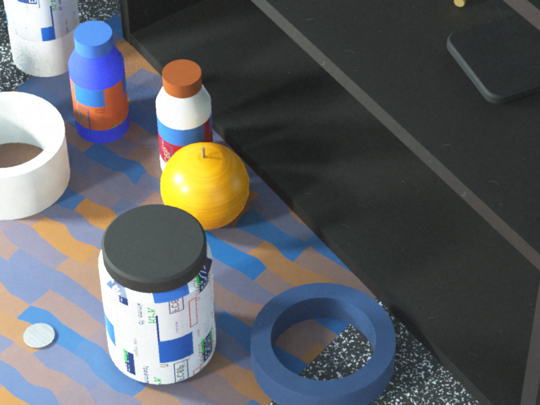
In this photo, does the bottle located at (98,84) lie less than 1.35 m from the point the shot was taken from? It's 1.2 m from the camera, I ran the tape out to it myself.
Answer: yep
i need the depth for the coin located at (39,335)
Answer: about 1.123 m
